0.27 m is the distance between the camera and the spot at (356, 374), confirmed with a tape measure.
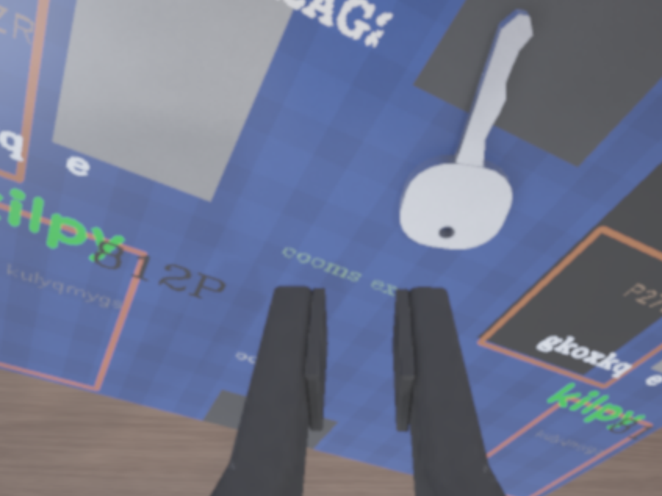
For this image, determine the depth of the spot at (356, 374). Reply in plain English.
That's given as 0.27 m.

